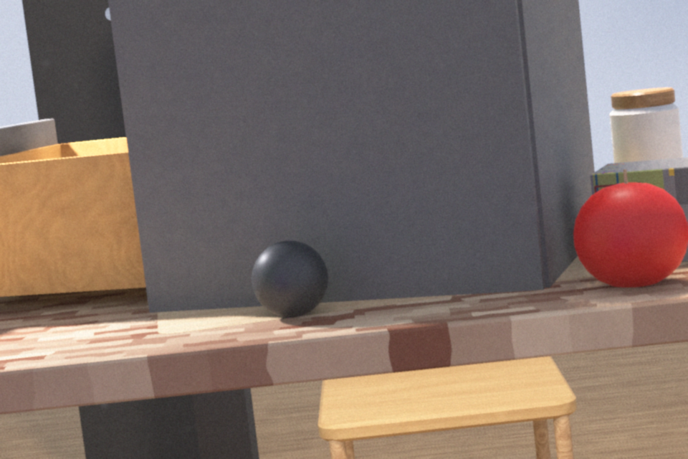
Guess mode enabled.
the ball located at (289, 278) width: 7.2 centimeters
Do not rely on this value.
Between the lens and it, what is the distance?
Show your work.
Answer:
Actual size ≈ 5.6 cm
Opposite edges: (251, 278), (327, 278)
Apparent size = 327 - 251 = 76 px
Focal length ≈ 1480 px
Distance from the camera = focal length * actual size / apparent size = 1480 * 5.6 / 76 = 109.1 cm
